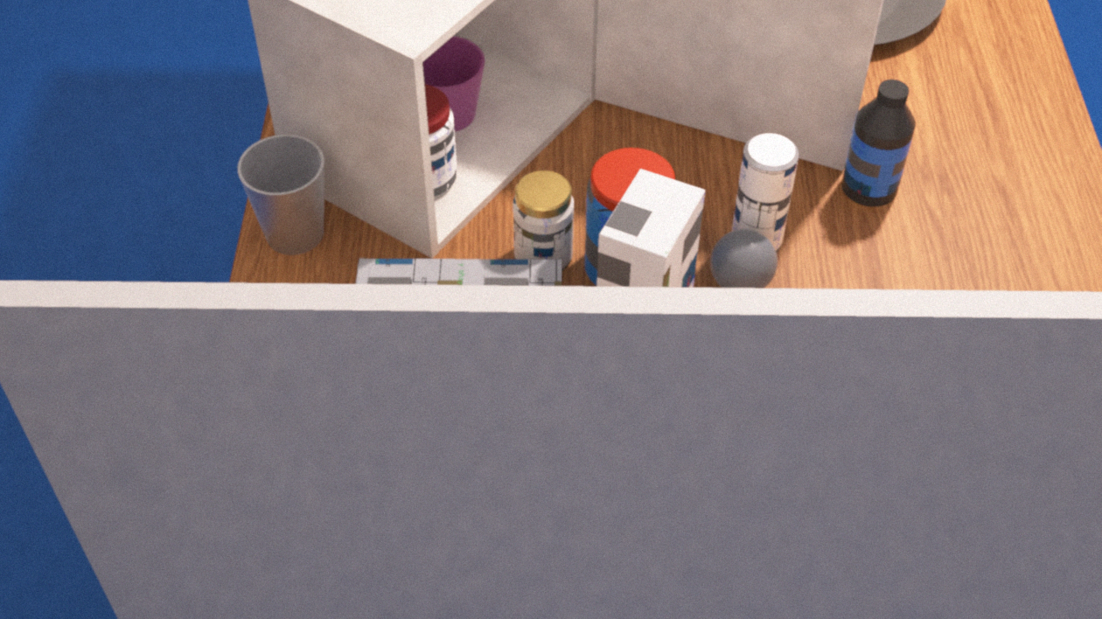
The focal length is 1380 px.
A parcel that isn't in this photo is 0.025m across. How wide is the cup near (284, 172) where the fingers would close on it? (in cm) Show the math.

Depth ≈ 138.9 cm
Endpoints: (247, 194), (323, 194)
Span in pixels = 323 - 247 = 76 px
Real span = depth · span in pixels / focal length = 138.9 · 76 / 1380 = 7.6 cm
